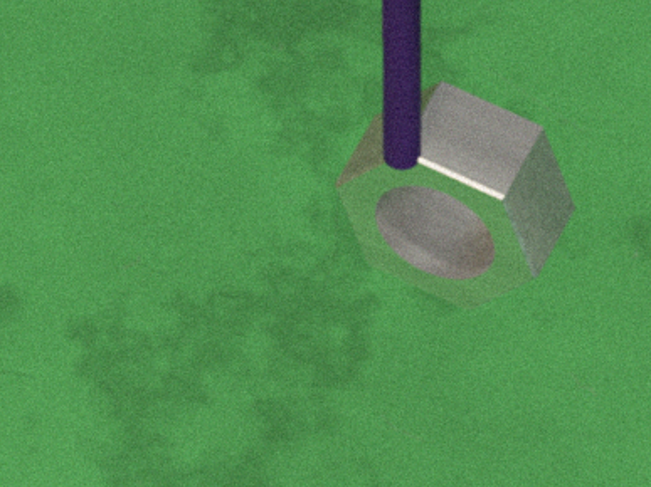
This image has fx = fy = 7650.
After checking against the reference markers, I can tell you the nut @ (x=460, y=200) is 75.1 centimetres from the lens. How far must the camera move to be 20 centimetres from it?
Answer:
55.1 centimetres
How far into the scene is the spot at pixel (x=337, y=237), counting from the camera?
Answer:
about 118.4 centimetres
